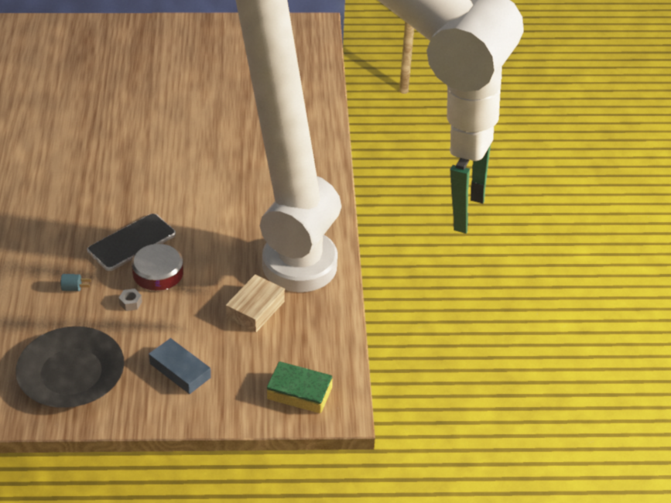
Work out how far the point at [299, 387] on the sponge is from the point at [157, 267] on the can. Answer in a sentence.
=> Taking depth into account, the point at [299, 387] on the sponge and the point at [157, 267] on the can are 0.34 meters apart.
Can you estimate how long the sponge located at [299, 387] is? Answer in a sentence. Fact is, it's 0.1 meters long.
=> The overall length of the sponge located at [299, 387] works out to 0.1 meters.
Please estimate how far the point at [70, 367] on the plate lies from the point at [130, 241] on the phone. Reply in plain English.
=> Straight-line distance, the point at [70, 367] on the plate to the point at [130, 241] on the phone: 0.32 meters.
